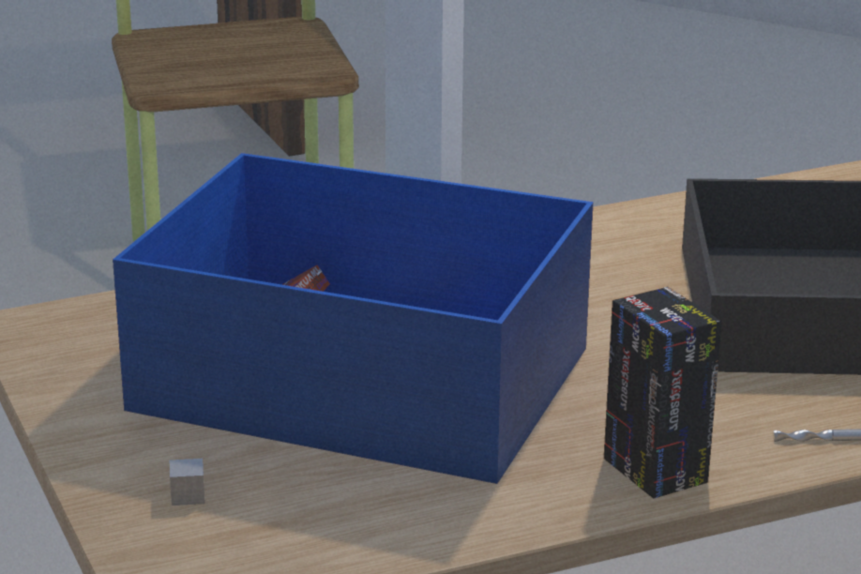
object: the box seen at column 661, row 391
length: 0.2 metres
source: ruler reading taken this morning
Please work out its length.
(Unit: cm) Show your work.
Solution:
True size = 20.0 cm (as stated)
No estimate is needed, so the answer is 20.0 cm.
